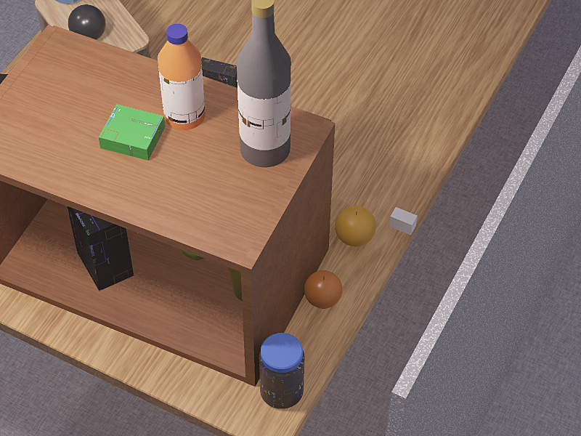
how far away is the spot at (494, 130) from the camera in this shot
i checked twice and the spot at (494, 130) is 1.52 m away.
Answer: 1.52 m.
